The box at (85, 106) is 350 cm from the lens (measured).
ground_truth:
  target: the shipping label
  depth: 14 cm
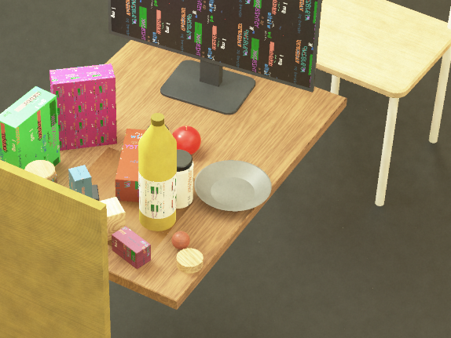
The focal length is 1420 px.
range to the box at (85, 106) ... 350 cm.
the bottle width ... 8 cm.
